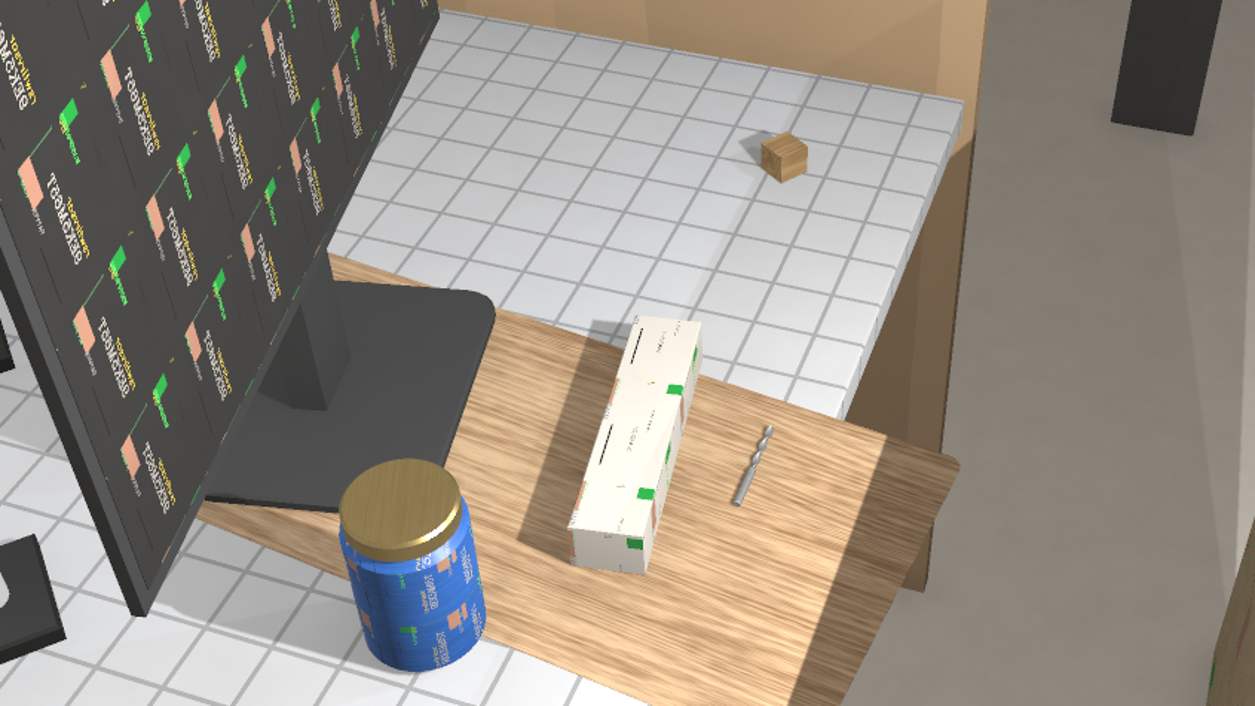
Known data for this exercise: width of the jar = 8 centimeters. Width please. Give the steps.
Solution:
Real size = 8.0 cm (your figure)
Answer: 8.0 cm
